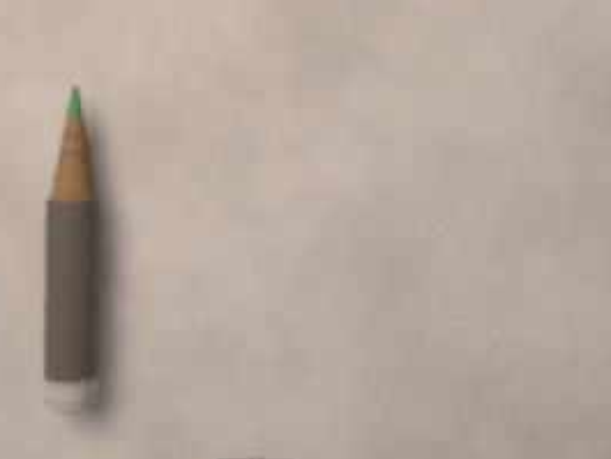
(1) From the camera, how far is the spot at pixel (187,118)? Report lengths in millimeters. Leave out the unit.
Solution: 230
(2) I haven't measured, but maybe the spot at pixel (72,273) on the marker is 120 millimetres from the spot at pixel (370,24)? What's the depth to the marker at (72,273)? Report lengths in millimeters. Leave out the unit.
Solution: 219
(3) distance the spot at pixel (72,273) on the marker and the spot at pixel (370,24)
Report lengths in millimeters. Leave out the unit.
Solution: 125
